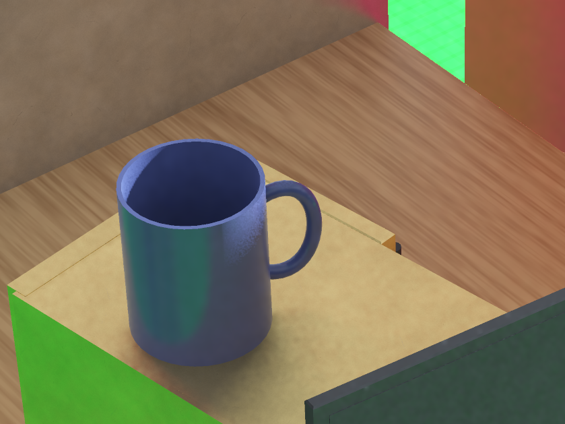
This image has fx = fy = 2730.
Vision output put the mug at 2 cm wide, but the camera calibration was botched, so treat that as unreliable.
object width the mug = 13 cm
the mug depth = 165 cm
